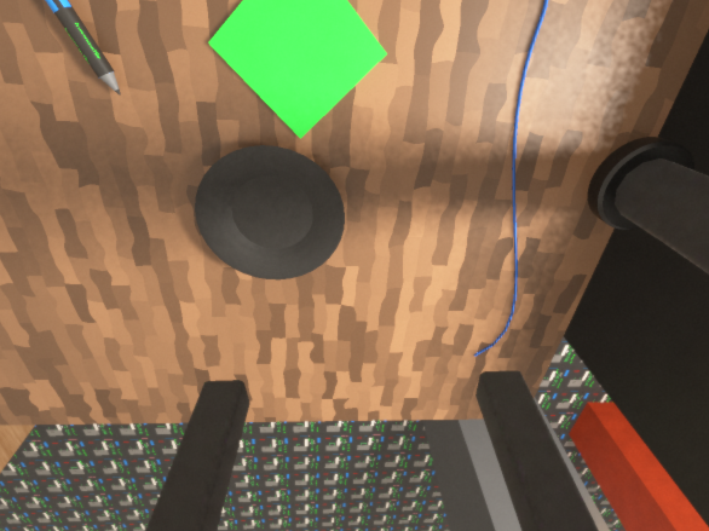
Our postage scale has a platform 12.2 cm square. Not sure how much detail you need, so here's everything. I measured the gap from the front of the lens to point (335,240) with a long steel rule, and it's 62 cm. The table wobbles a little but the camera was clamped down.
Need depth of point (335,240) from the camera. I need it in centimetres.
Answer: 62 cm
